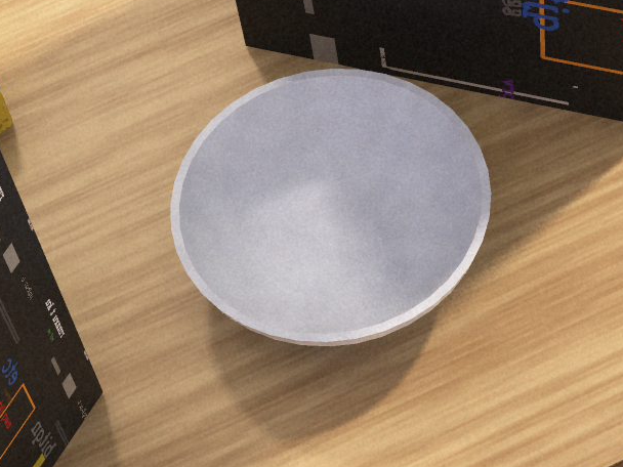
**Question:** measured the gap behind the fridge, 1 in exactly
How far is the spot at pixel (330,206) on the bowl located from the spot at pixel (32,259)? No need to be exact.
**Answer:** 6 in

